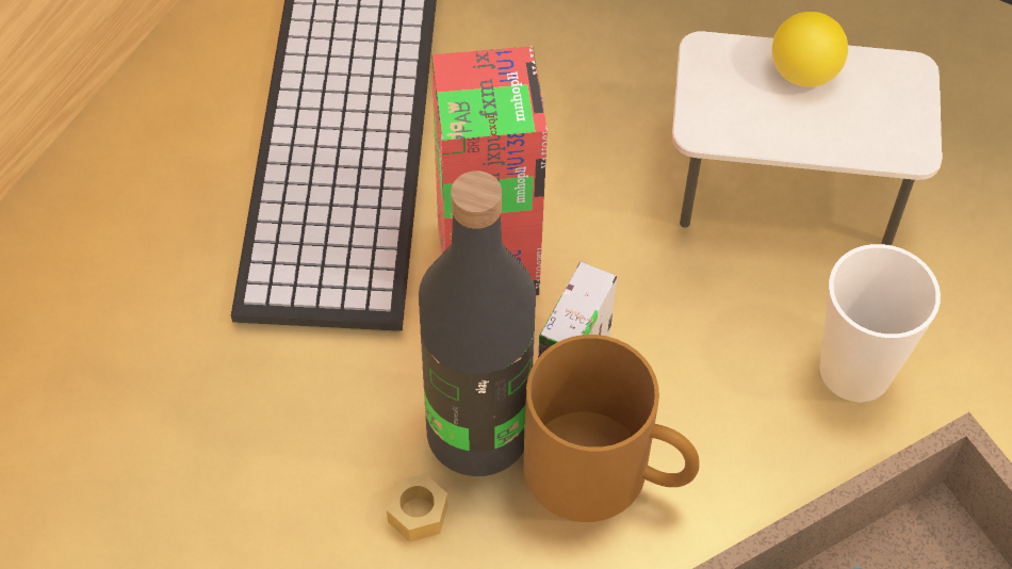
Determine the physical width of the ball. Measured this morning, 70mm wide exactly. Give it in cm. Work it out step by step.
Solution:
Actual span = 7.0 cm (given)
Answer: 7.0 cm
